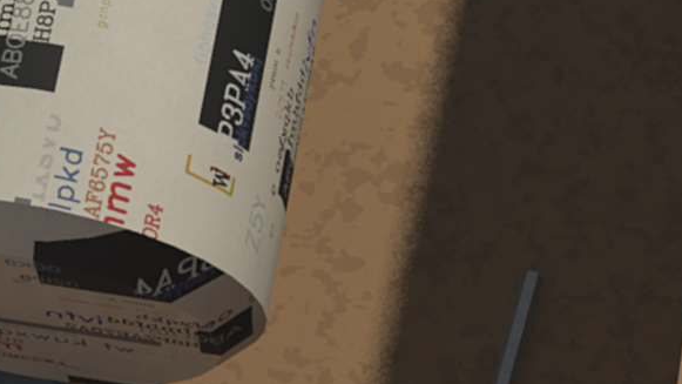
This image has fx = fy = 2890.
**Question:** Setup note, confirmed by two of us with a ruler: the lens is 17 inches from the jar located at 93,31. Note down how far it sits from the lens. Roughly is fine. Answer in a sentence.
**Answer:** In camera coordinates, the jar located at 93,31 has a depth of 17 inches.

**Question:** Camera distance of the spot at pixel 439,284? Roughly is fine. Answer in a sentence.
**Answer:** The spot at pixel 439,284 has a depth from the camera of 21 inches.

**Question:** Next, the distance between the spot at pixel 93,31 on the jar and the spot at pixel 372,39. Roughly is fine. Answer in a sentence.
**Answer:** The 3D distance between the spot at pixel 93,31 on the jar and the spot at pixel 372,39 comes to 5 inches.

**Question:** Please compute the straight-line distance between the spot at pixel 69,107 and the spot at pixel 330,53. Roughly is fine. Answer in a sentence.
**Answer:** A straight line from the spot at pixel 69,107 to the spot at pixel 330,53 would be 5 inches long.

